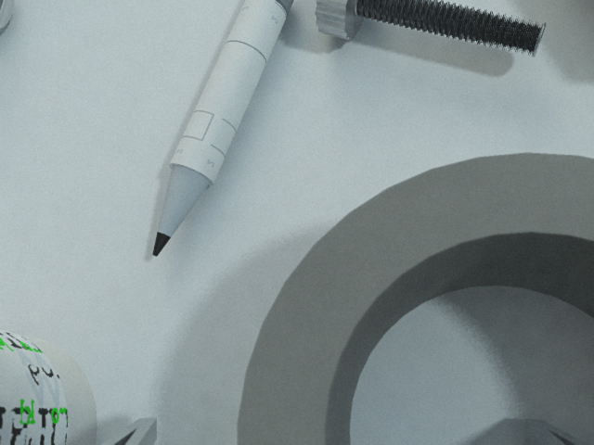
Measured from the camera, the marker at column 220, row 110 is 17.4 cm away.
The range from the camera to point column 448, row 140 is 17.3 cm.
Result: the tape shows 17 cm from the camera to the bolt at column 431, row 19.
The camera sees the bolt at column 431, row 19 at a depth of 17 cm.
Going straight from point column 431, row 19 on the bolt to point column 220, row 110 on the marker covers 6.6 cm.
